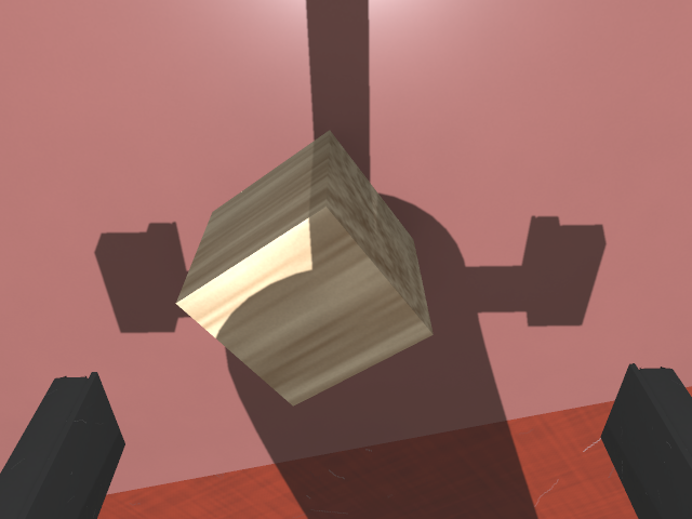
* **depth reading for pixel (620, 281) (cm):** 19
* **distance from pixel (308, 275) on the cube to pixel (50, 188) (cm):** 9.4
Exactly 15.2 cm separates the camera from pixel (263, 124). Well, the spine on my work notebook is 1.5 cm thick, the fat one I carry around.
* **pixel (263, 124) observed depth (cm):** 15.2
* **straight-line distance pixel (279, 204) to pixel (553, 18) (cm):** 8.3
